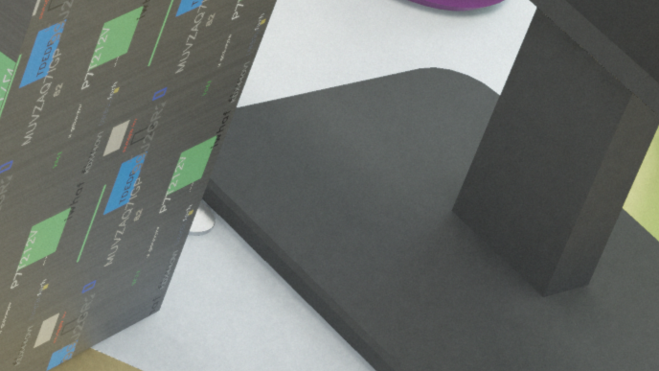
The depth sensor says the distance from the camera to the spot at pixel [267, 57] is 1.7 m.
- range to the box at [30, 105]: 1.4 m
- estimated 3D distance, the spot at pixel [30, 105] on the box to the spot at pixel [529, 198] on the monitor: 0.3 m
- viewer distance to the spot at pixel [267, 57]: 1.7 m
